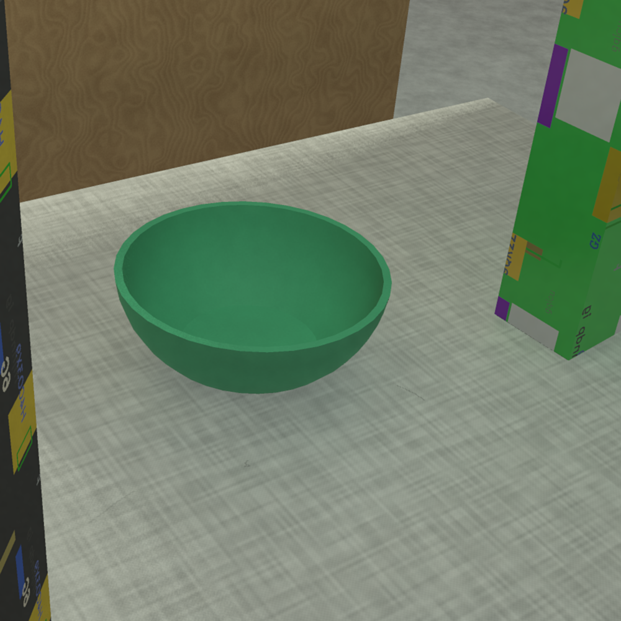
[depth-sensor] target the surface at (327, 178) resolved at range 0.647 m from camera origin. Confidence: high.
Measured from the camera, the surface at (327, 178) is 0.647 m away.
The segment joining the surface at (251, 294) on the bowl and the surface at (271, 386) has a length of 0.089 m.
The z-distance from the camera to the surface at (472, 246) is 0.595 m.
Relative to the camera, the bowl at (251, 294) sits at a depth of 0.522 m.
